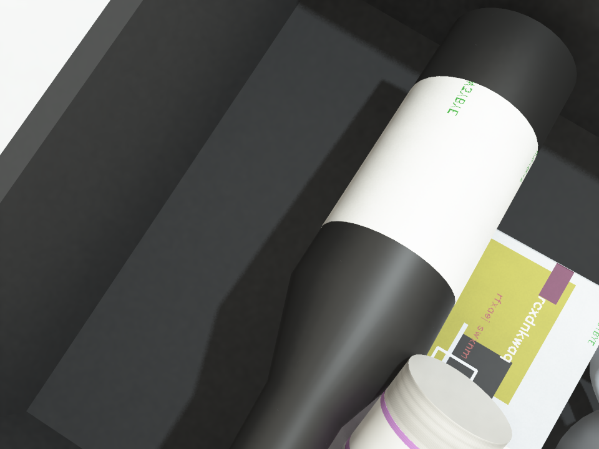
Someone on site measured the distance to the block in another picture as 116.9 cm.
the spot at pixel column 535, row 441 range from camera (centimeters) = 31.3
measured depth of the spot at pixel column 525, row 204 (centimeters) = 40.3
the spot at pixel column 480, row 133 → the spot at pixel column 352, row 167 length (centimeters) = 12.5
